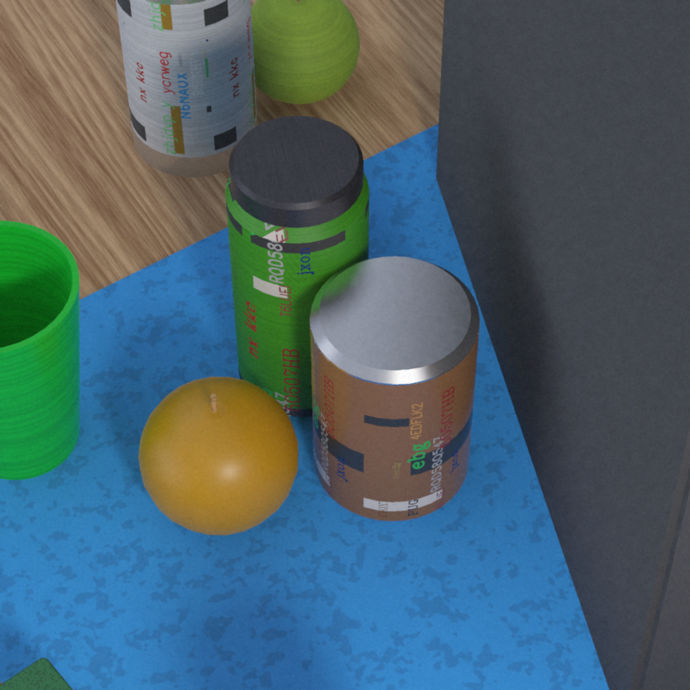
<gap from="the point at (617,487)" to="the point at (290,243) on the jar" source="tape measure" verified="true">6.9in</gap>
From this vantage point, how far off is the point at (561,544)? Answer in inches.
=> 32.9in
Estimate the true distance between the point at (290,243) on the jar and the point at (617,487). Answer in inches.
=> 6.9in
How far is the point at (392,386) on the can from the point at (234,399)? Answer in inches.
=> 3.2in
